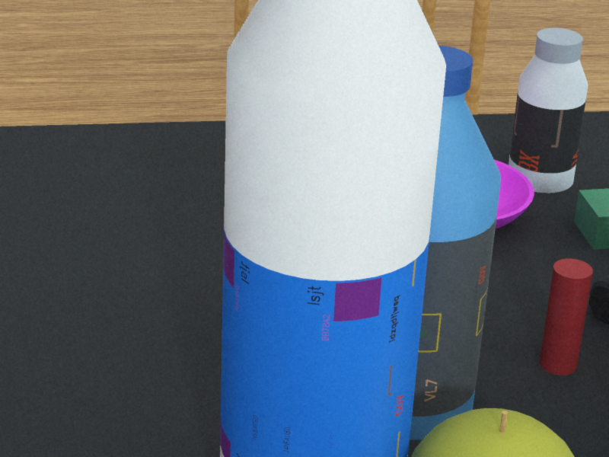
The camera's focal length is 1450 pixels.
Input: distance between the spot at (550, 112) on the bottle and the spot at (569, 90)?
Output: 1.9cm
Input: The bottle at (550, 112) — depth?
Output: 95.7cm
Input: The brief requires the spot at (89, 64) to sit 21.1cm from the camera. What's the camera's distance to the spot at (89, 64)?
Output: 303cm
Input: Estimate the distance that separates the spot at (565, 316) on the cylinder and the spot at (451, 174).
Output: 14.6cm
